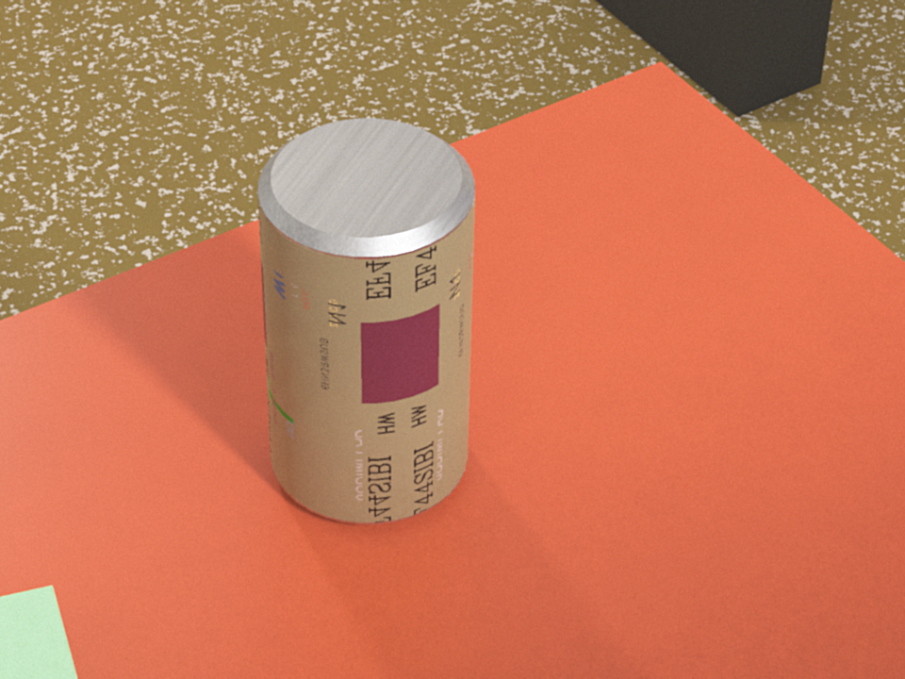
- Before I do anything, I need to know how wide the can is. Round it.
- Looks like 6 cm.
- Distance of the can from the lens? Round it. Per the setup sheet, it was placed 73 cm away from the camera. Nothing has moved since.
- Based on your figure, 73 cm.
